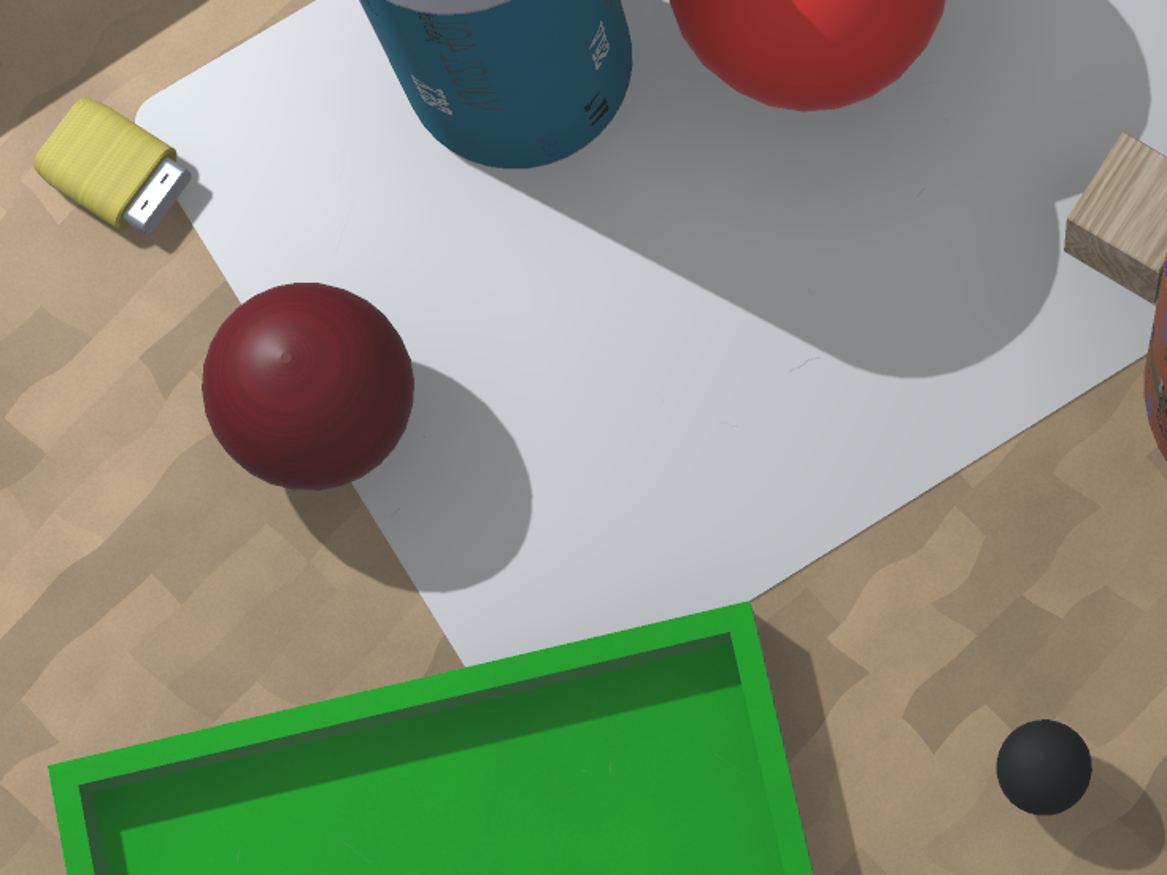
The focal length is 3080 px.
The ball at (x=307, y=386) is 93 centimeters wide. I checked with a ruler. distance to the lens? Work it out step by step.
93 centimeters can't be right, so I'll go by the picture.
Real size ≈ 5.5 cm
Edge pixels: (202, 386), (413, 386)
Size in the image = 413 - 202 = 211 px
Depth = focal length · real size / size in the image = 3080 · 5.5 / 211 = 80.3 cm
